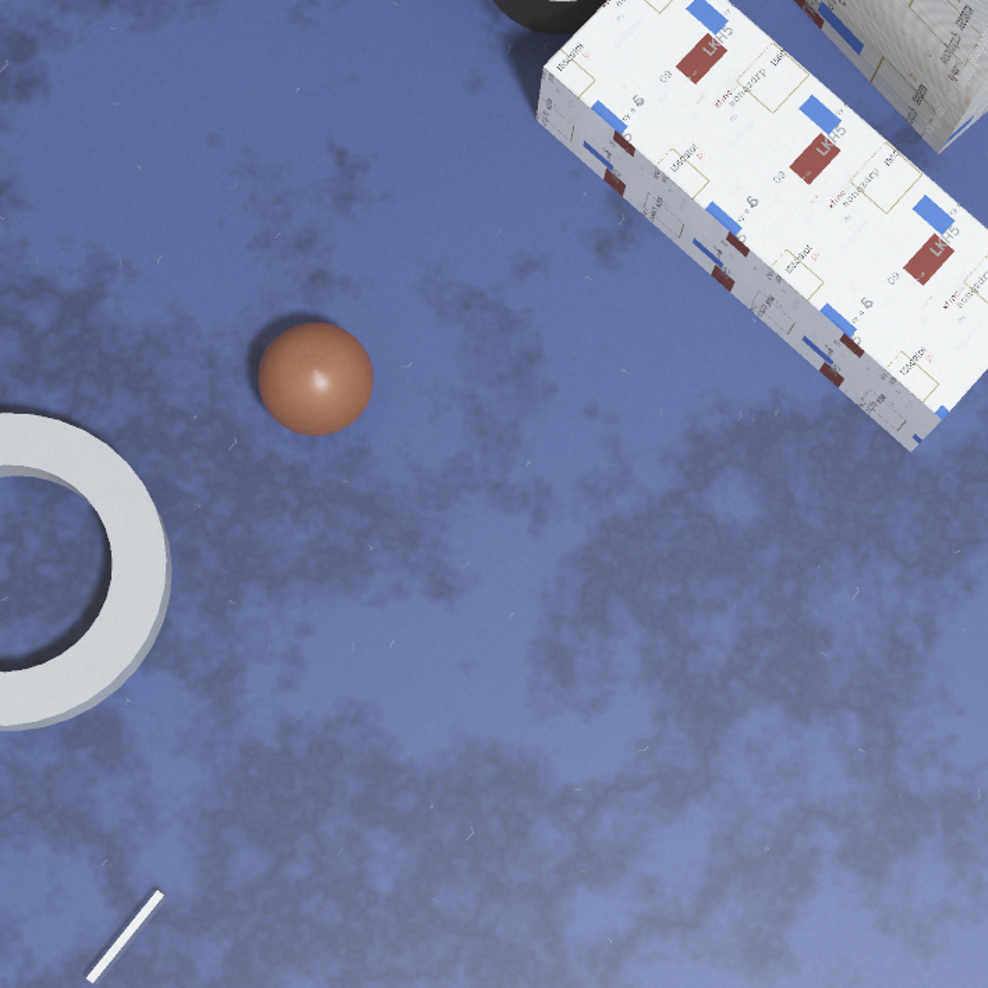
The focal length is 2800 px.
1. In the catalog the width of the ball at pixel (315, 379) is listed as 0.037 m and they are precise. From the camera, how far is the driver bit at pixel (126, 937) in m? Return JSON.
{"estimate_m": 0.901}
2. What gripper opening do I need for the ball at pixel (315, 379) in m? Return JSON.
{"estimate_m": 0.037}
